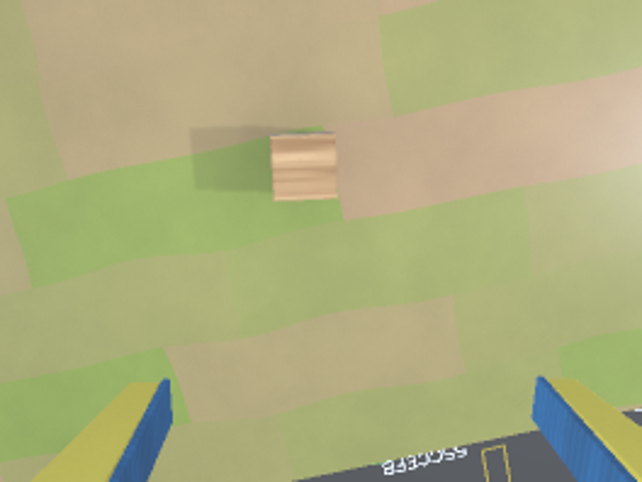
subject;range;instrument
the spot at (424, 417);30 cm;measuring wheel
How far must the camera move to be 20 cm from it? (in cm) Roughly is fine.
10
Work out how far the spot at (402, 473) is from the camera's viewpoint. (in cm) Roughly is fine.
31
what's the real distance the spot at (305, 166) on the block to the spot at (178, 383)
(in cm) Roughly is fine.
15
